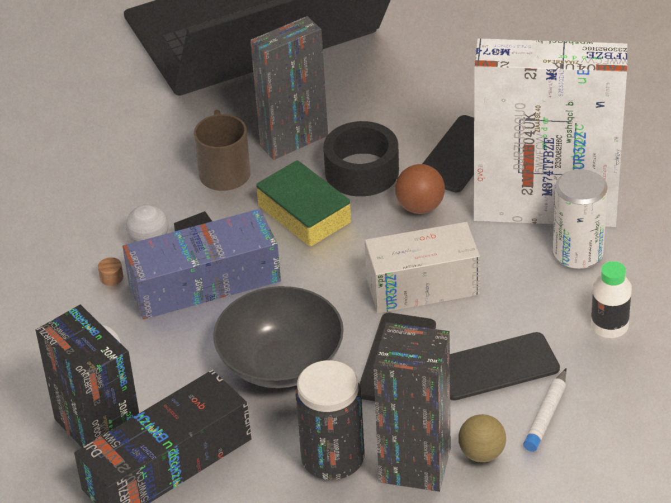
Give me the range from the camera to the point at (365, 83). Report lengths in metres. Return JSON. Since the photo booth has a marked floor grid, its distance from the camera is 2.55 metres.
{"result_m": 2.55}
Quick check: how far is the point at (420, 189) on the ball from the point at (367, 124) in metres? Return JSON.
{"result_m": 0.14}
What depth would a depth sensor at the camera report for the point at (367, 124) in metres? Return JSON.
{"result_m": 2.43}
